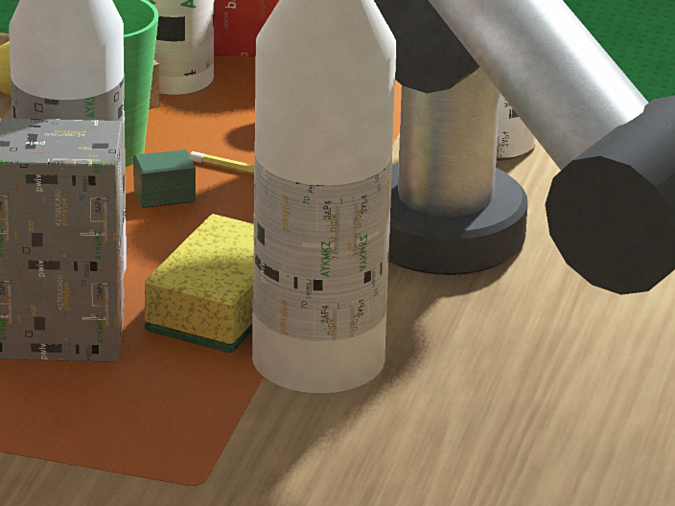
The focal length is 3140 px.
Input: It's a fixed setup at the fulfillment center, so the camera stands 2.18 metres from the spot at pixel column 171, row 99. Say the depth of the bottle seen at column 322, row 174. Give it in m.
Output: About 1.79 metres.
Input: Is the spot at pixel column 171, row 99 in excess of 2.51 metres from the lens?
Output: No.
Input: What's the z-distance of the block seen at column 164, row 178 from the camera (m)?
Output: About 2.04 metres.
